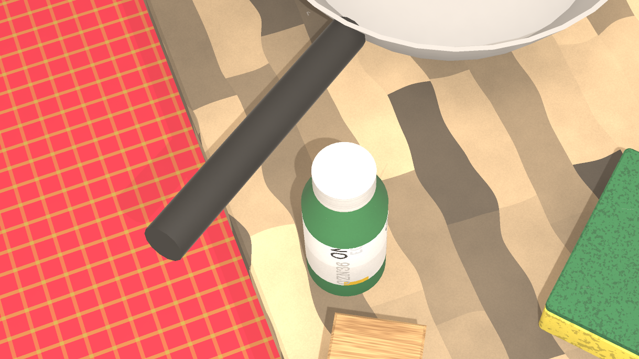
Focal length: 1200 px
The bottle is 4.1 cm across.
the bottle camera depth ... 56.6 cm
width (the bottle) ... 4.1 cm
